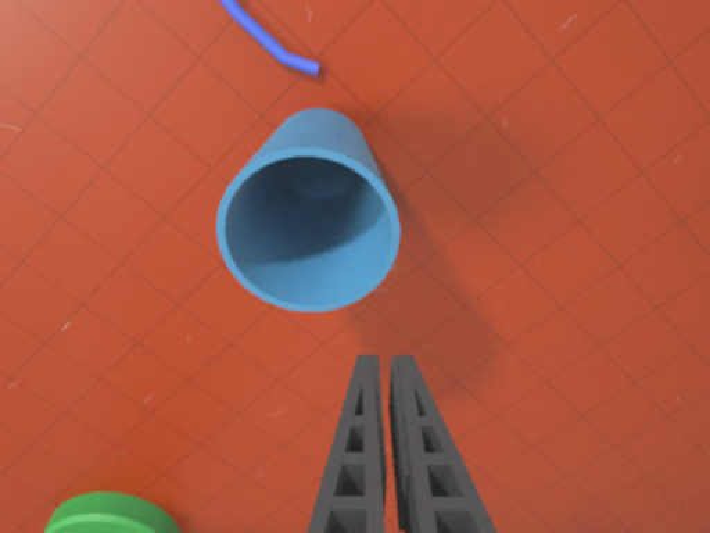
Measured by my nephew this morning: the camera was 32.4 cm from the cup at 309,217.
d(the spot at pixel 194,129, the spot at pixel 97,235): 8.7 cm
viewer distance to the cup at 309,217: 32.4 cm
